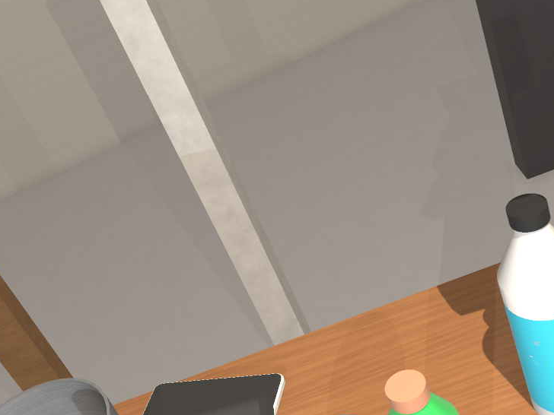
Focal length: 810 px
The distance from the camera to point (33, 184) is 392.1 cm.
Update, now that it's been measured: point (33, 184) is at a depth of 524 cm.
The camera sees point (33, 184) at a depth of 524 cm.
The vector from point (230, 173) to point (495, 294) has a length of 150.4 cm.
